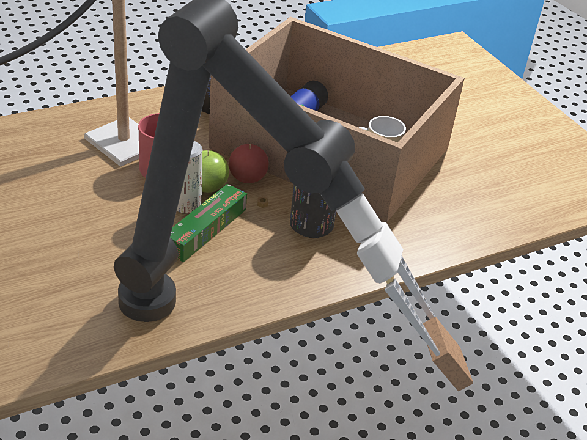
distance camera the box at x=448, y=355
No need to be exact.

47 in

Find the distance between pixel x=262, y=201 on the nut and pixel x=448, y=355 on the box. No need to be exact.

24 in

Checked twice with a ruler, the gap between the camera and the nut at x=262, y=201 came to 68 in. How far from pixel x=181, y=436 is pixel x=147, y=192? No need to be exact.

40 in

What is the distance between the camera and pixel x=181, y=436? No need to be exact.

85 in

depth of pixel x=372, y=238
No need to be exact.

48 in

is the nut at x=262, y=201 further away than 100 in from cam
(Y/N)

N

